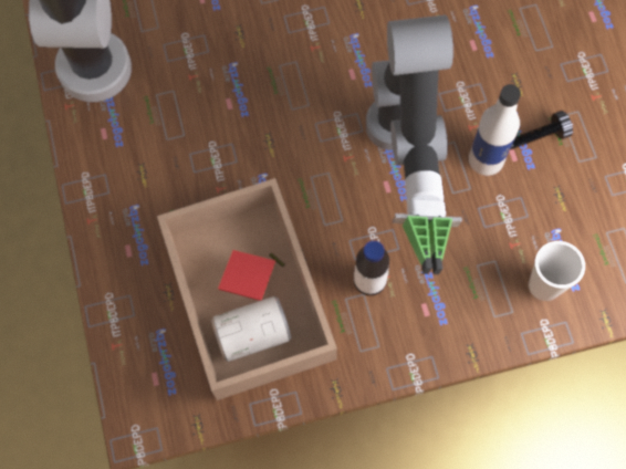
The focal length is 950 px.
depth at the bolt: 5.3 feet
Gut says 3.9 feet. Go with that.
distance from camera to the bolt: 5.3 feet
